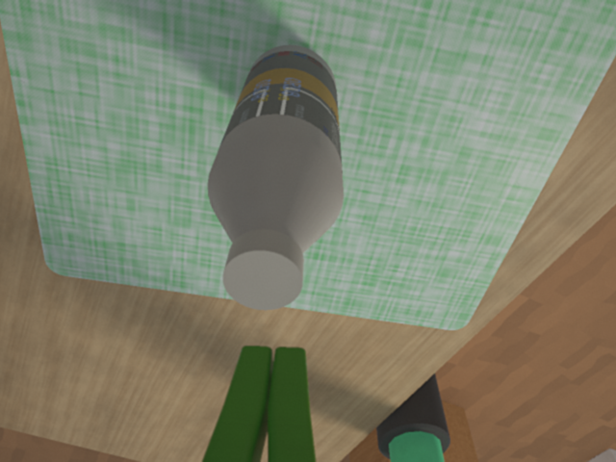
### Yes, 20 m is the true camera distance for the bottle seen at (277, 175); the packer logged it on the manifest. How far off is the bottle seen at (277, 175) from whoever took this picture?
I think there's been a mix-up: it looks like 19.8 cm, not 20 m.

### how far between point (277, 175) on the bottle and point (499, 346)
165.2 cm.

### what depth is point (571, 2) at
30.1 cm.

